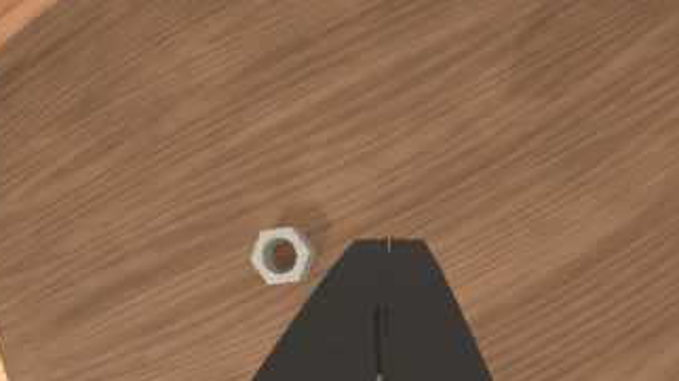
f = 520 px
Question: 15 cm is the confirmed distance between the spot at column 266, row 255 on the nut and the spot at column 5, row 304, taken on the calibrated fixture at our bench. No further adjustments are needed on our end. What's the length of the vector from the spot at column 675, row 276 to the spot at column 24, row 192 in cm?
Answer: 29 cm.

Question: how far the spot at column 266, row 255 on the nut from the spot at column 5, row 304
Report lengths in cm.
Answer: 15 cm.

